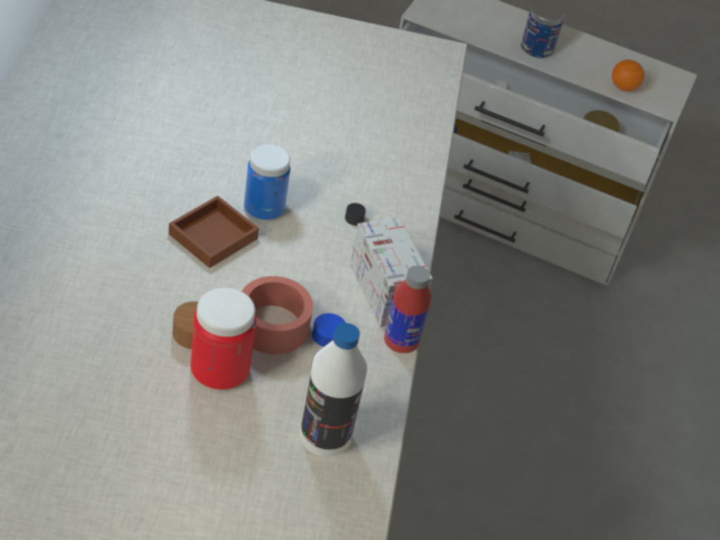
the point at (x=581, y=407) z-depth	289 centimetres
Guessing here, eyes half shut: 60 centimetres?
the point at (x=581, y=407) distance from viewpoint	289 centimetres
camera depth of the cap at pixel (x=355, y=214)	185 centimetres
